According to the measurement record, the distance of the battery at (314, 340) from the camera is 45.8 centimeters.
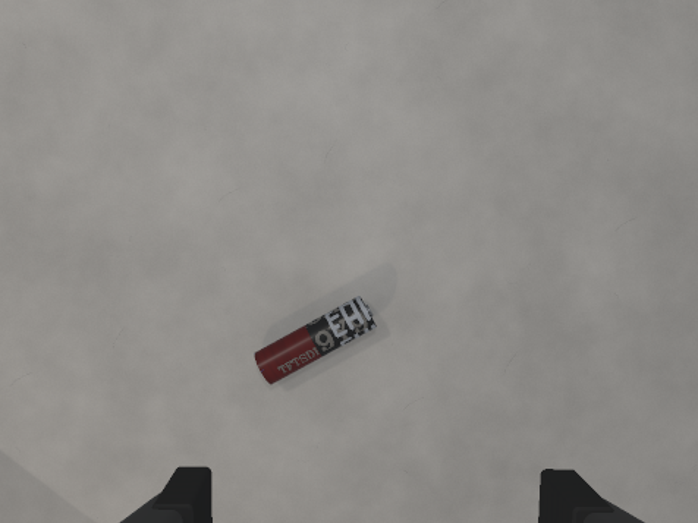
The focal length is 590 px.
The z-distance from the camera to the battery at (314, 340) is 45.8 centimeters.
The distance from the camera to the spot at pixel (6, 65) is 46.1 centimeters.
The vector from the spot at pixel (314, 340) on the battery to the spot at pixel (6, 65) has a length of 32.5 centimeters.
